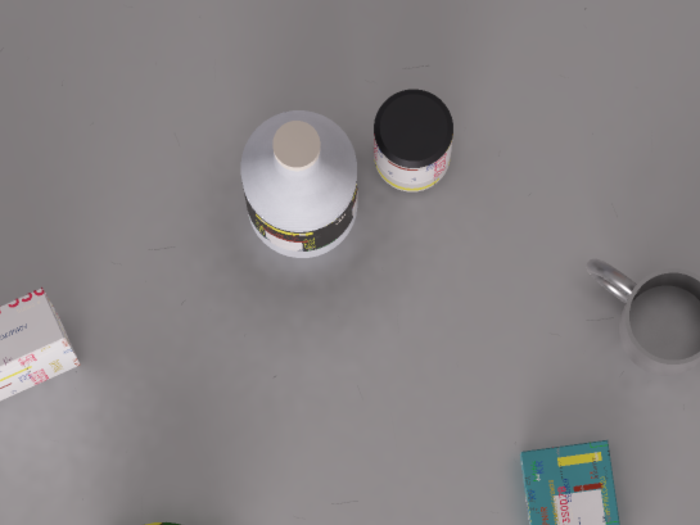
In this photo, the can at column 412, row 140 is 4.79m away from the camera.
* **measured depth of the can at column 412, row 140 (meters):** 4.79
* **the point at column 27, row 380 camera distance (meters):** 4.89
